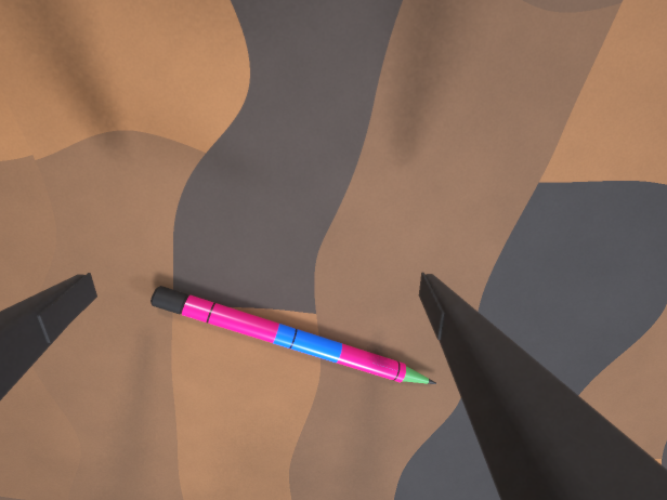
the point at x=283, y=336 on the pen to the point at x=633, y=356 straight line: 0.153 m
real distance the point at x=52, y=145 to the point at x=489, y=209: 0.15 m
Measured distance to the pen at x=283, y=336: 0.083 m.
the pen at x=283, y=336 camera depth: 0.083 m
